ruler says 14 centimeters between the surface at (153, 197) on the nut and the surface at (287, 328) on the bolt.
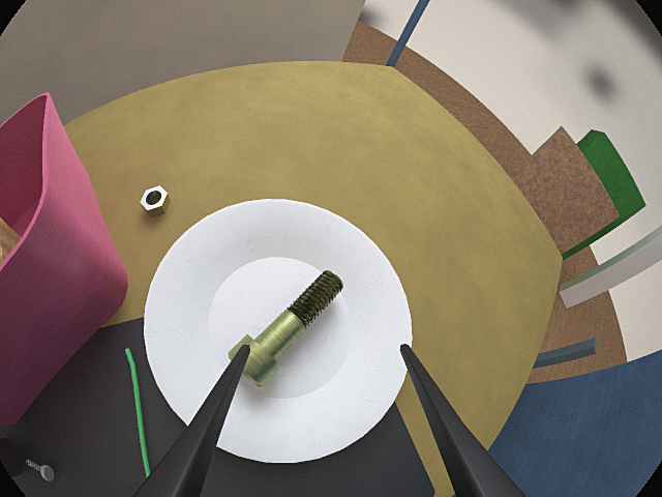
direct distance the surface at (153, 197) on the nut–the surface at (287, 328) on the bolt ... 14 centimeters
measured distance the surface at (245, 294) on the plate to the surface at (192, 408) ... 7 centimeters
